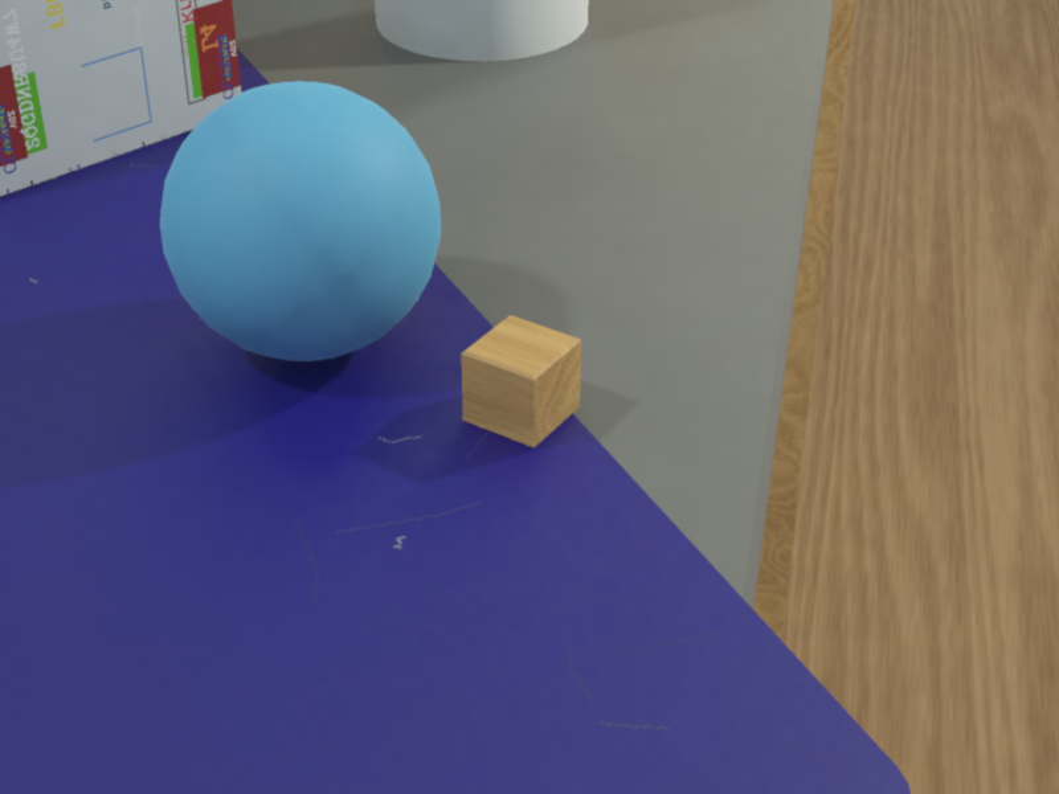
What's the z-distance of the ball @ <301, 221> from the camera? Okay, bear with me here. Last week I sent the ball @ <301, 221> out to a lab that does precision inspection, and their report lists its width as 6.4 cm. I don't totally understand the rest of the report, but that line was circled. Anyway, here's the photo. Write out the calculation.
Real size ≈ 6.4 cm (as stated)
Endpoints: (160, 221), (440, 221)
Apparent size = 440 - 160 = 280 px
Focal length ≈ 1680 px
Distance = focal length × real size / apparent size = 1680 × 6.4 / 280 = 38.4 cm
